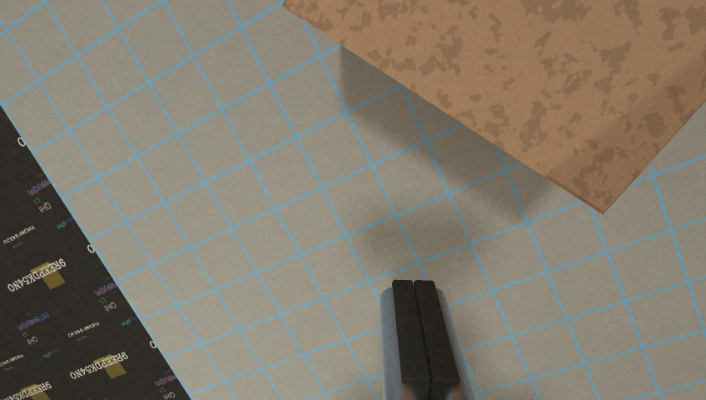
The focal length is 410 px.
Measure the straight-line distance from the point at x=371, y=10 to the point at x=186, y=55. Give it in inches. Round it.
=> They're about 5 inches apart.
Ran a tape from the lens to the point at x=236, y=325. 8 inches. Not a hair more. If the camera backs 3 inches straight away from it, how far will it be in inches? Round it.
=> That would be 11 inches.
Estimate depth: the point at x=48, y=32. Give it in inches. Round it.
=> It's 7 inches away.
